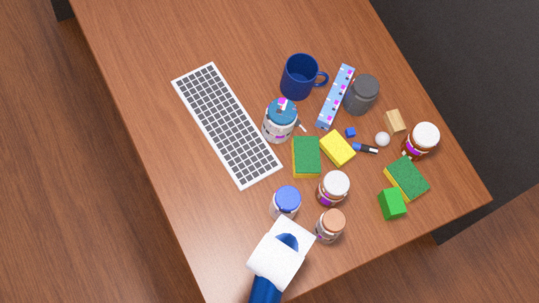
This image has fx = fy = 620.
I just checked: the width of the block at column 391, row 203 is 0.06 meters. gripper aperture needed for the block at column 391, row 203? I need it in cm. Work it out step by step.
Real span = 6.0 cm (from the question)
Answer: 6.0 cm
